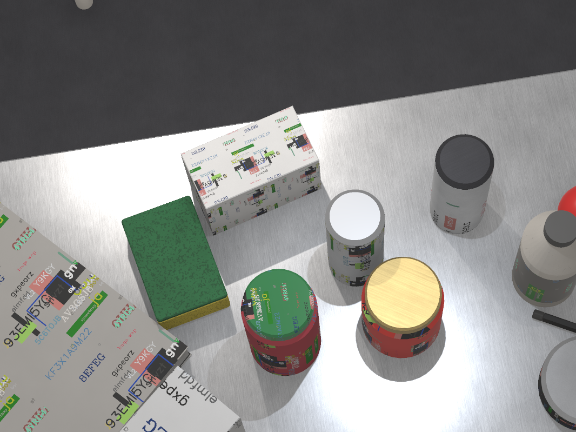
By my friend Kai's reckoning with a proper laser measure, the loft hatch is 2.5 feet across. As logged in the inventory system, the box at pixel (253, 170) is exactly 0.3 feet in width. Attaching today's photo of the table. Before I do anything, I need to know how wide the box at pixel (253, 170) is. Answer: 0.3 feet
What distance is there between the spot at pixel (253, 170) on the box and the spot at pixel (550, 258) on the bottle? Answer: 0.7 feet
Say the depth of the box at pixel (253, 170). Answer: 3.7 feet
